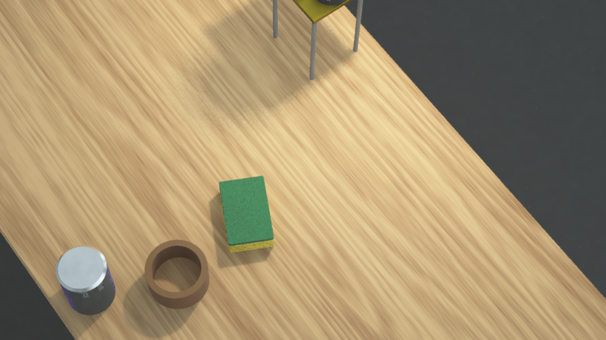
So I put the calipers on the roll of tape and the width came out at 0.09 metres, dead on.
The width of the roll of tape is 0.09 metres.
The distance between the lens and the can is 1.63 metres.
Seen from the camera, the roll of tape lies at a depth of 1.74 metres.
